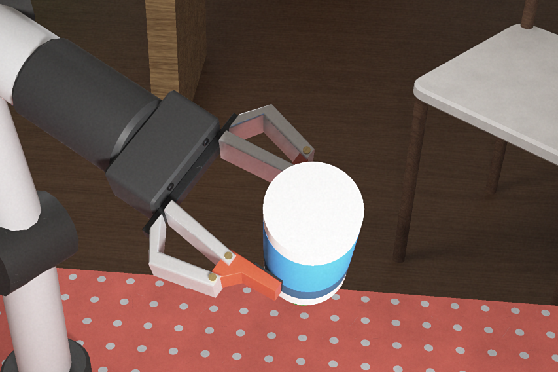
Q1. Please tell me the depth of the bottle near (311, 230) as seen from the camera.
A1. Looks like 0.434 m.

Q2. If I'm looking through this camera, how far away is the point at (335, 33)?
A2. I'd say 2.935 m.

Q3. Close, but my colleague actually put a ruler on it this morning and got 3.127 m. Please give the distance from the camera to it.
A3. 3.127 m from the camera.

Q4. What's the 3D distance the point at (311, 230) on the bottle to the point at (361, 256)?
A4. It comes to 1.717 m.

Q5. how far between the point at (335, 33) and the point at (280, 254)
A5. It comes to 2.723 m.

